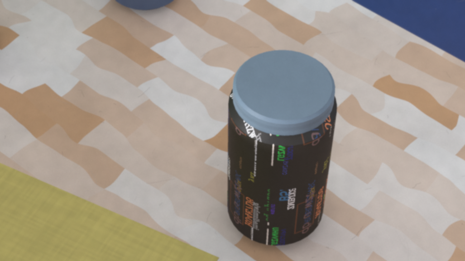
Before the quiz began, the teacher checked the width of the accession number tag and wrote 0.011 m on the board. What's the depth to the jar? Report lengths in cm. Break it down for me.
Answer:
Physical size ~ 7.1 cm
Edge pixels: (228, 146), (331, 148)
Apparent size = sqrt((331 - 228)**2 + (148 - 146)**2) = 103 px
Focal length ~ 980 px
Depth = focal length * physical size / apparent size = 980 * 7.1 / 103 = 67.6 cm
